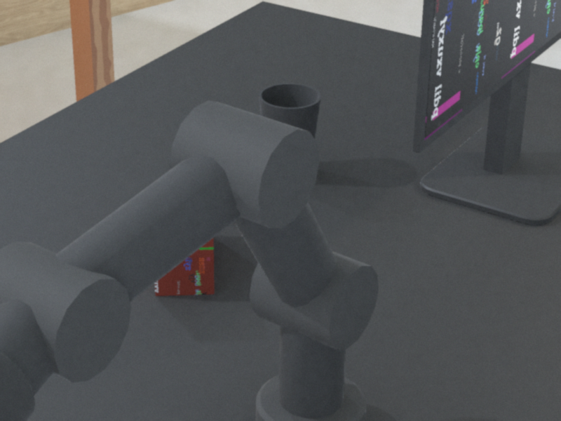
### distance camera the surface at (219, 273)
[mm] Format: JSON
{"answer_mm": 1416}

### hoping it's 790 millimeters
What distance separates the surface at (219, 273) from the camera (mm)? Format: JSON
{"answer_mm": 1416}

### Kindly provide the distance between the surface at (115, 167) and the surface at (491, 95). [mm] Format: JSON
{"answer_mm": 472}

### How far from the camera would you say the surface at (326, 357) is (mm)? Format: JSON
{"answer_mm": 1114}

